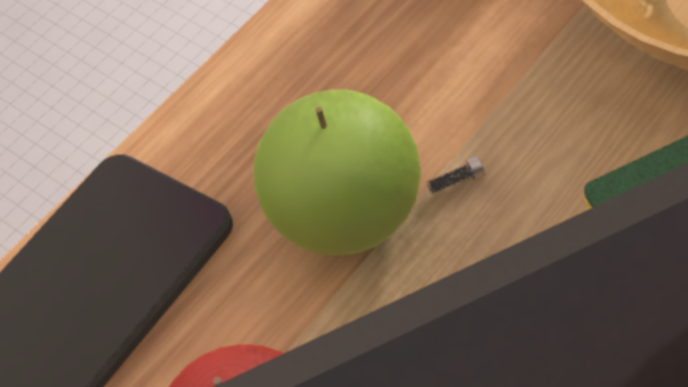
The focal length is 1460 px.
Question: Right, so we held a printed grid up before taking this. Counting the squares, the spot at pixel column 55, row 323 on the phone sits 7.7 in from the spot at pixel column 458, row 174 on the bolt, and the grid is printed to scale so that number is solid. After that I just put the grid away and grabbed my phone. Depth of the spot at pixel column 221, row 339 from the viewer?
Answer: The camera is 26.2 in from the spot at pixel column 221, row 339.

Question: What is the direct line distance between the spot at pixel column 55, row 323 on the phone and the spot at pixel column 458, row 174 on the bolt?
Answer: Straight line: 7.7 in.

